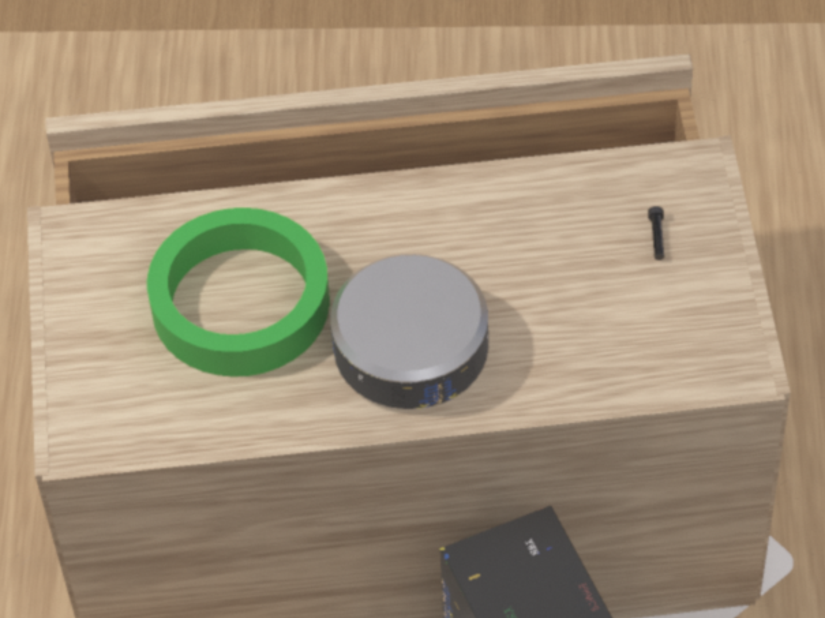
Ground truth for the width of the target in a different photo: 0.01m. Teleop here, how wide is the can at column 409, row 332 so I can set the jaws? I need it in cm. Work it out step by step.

Distance ≈ 140.4 cm
Endpoints: (332, 332), (487, 332)
Span in the image = 487 - 332 = 155 px
Focal length ≈ 2620 px
Physical span = distance × span in the image / focal length = 140.4 × 155 / 2620 = 8.3 cm
